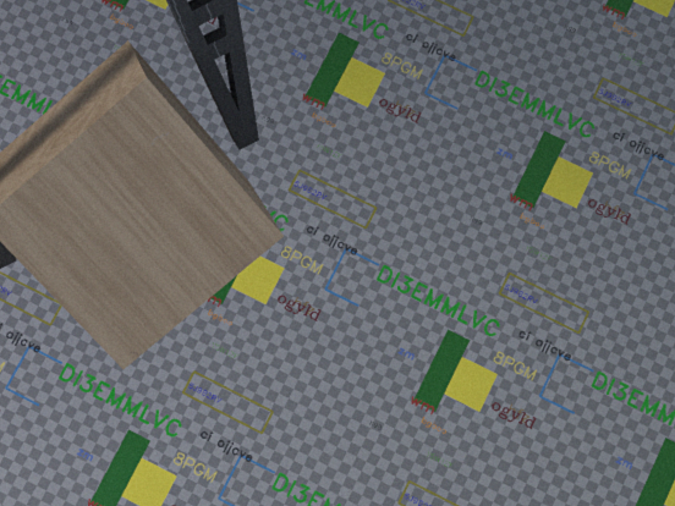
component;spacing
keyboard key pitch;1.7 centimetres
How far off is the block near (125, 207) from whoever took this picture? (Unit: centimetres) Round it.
approx. 25 centimetres
